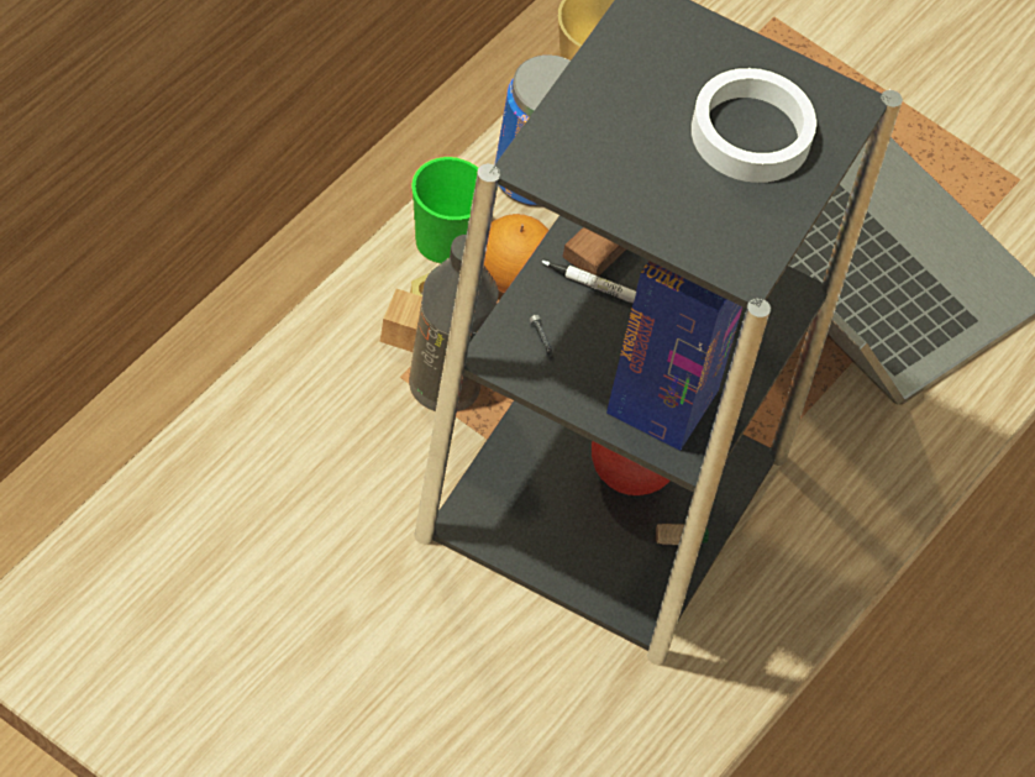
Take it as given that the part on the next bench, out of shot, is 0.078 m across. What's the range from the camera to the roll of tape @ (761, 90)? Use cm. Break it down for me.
Real span ≈ 9.3 cm
Edge pixels: (696, 111), (812, 140)
Apparent span = √((812 - 696)² + (140 - 111)²) = 120 px
Focal length ≈ 3510 px
Depth = focal length · real span / apparent span = 3510 · 9.3 / 120 = 272.0 cm
